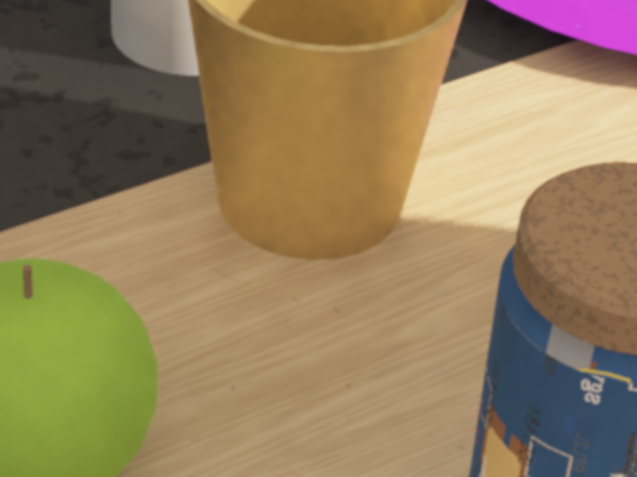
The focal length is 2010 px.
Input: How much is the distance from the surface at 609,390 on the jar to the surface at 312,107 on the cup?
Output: 17 cm
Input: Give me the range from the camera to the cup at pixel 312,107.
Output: 62 cm
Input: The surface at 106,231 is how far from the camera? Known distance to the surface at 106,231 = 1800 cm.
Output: 1800 cm can't be right. It looks like about 67 cm.
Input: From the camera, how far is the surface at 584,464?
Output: 49 cm
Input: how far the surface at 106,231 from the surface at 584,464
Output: 23 cm
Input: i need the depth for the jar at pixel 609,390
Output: 48 cm
